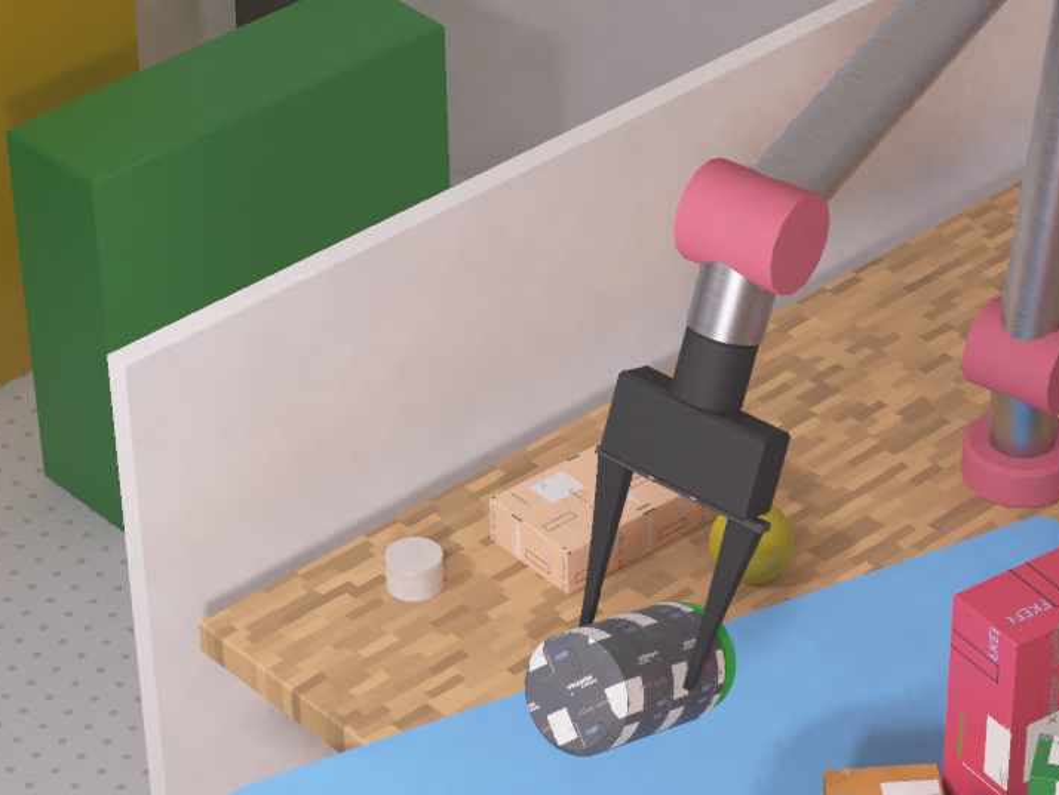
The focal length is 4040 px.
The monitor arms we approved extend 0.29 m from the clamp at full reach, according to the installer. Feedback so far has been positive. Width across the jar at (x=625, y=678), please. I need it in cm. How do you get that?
Distance from the camera ≈ 260.0 cm
Endpoints: (611, 619), (649, 734)
Apparent size = sqrt((649 - 611)^2 + (734 - 619)^2) = 121 px
Physical size = distance from the camera * apparent size / focal length = 260.0 * 121 / 4040 = 7.8 cm
